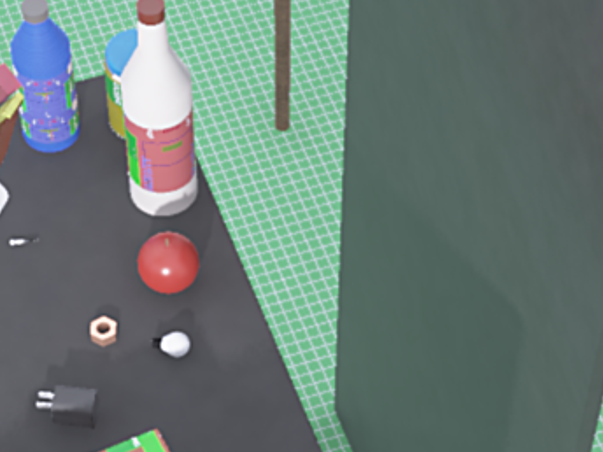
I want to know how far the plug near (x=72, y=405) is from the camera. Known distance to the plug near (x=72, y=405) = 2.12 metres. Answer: 2.12 metres, going by the figure you gave.
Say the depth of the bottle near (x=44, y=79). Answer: It's 2.28 metres away.
